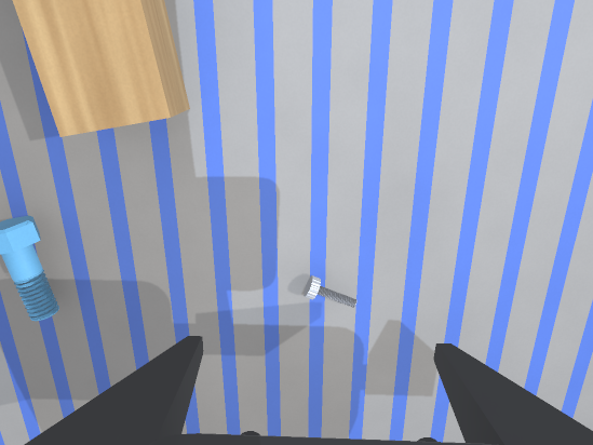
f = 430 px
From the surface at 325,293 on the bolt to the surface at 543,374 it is 4.5 in.
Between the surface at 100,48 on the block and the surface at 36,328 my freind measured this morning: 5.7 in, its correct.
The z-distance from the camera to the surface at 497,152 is 7.2 in.
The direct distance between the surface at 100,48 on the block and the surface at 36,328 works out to 5.7 in.
